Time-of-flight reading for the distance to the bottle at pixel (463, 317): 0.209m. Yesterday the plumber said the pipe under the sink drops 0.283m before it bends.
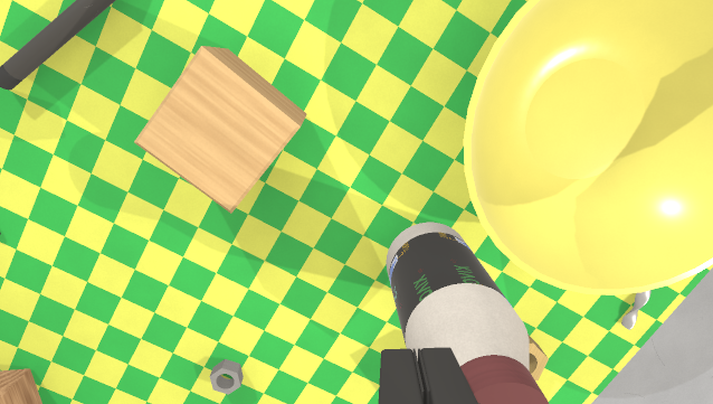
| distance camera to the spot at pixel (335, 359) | 0.348m |
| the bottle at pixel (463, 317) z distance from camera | 0.209m |
